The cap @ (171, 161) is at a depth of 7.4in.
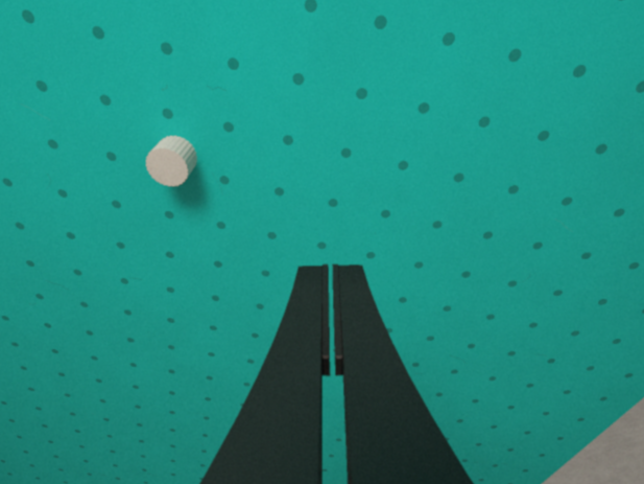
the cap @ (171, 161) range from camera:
7.4in
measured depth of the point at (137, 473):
16.1in
